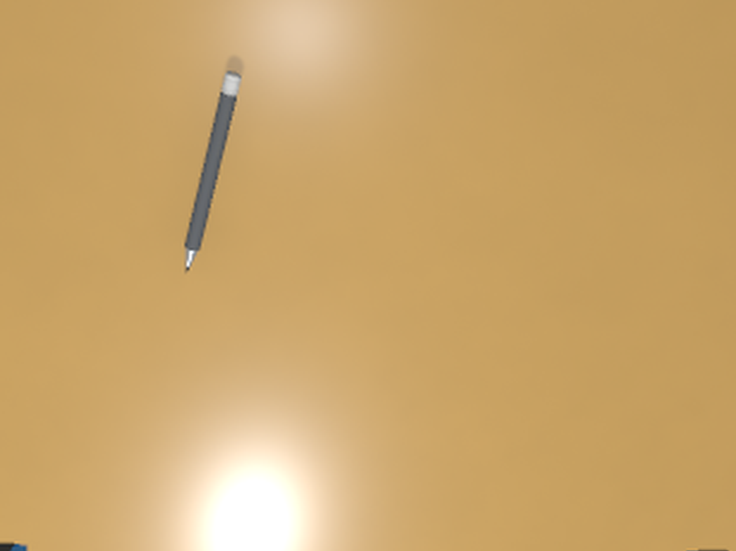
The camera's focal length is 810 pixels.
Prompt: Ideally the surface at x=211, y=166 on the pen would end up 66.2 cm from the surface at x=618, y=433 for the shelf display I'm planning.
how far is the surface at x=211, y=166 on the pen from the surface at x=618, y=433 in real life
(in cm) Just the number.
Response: 25.6

